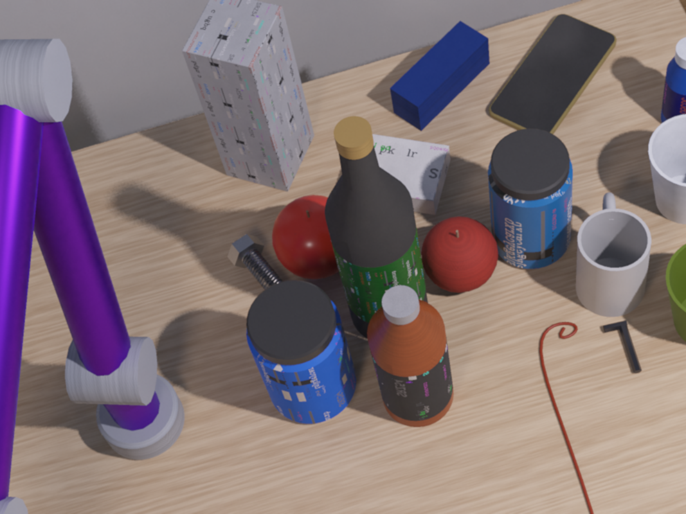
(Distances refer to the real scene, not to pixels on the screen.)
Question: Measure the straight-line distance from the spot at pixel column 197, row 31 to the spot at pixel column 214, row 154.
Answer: 212 millimetres

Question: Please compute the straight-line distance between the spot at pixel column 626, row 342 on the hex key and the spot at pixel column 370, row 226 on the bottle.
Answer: 295 millimetres

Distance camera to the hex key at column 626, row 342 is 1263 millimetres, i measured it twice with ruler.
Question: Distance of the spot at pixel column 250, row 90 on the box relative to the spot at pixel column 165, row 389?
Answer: 283 millimetres

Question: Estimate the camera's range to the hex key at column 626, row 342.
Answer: 1263 millimetres

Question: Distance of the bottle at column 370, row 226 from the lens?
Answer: 1131 millimetres

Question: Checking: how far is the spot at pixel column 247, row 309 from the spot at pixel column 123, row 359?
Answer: 202 millimetres

